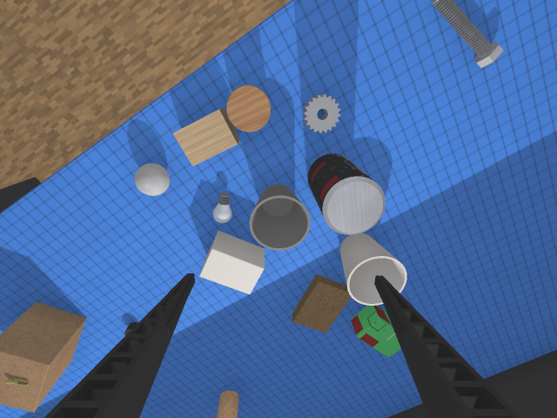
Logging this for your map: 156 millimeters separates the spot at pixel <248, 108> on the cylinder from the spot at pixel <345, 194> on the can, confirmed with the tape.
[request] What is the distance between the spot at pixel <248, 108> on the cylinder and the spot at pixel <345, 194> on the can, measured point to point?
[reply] 156 millimeters
